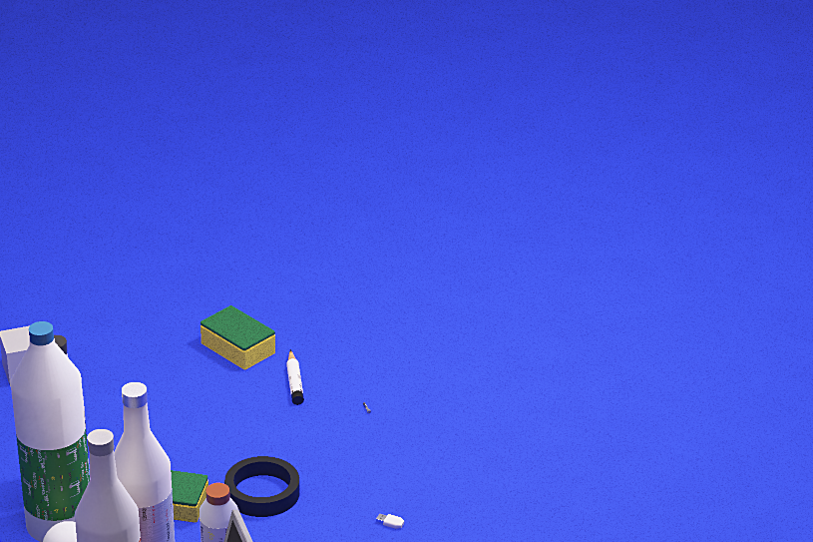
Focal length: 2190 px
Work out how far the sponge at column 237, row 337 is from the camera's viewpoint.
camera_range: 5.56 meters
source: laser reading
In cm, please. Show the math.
Depth ≈ 556.0 cm (your figure)
So the depth is 556.0 cm.
